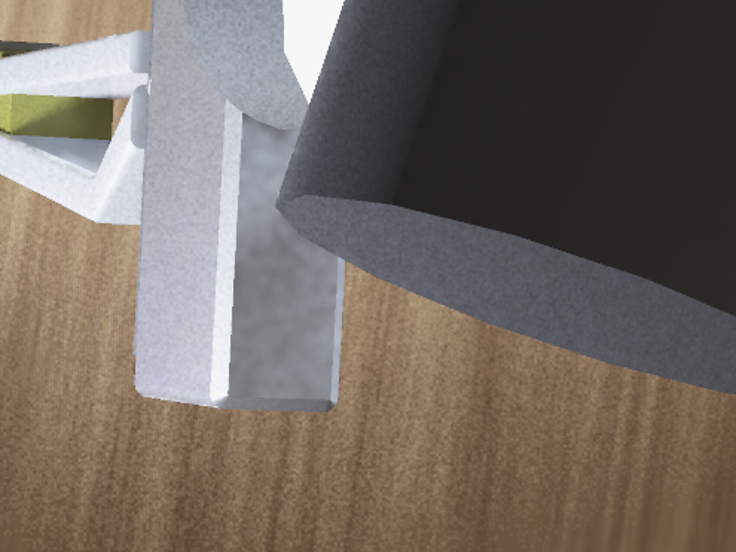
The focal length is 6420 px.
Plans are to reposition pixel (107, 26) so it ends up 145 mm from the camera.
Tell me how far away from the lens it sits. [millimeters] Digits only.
1658
